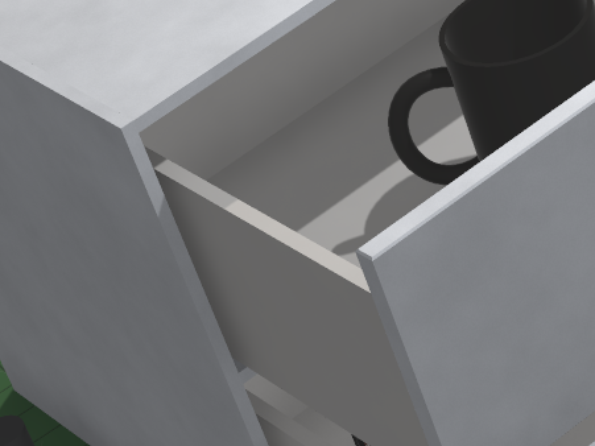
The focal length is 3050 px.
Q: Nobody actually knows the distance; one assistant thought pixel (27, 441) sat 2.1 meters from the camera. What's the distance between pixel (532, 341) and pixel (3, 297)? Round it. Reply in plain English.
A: The distance is about 0.5 meters.
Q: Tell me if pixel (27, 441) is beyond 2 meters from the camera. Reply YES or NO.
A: NO.
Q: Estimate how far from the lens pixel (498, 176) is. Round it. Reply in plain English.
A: Approximately 1.3 meters.
